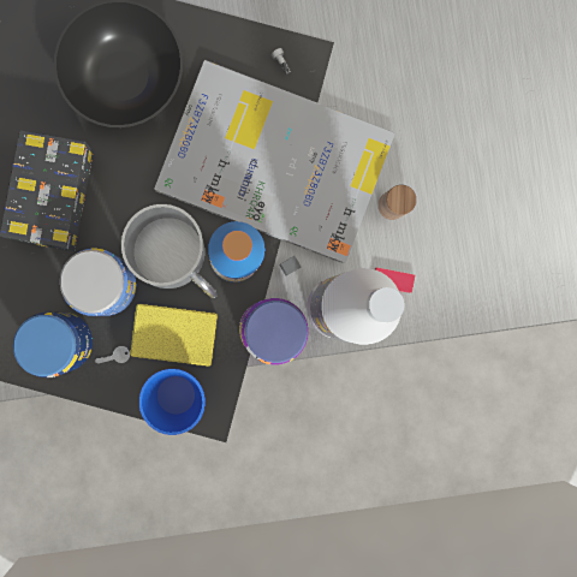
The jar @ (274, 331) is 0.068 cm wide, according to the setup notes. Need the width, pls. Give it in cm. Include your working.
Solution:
0.068 cm can't be right, so I'll go by the picture.
Depth ≈ 85.3 cm
Edge pixels: (244, 346), (303, 316)
Size in the image = √((303 - 244)² + (346 - 316)²) = 66 px
Focal length ≈ 830 px
True size = depth × size in the image / focal length = 85.3 × 66 / 830 = 6.8 cm
